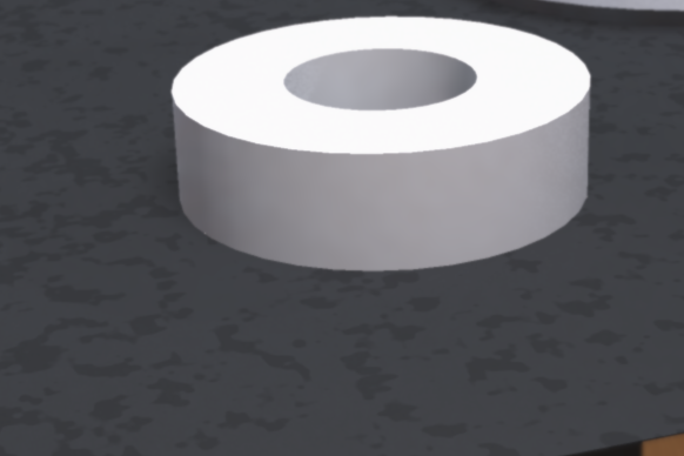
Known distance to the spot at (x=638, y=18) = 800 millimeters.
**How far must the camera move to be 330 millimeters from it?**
470 millimeters.

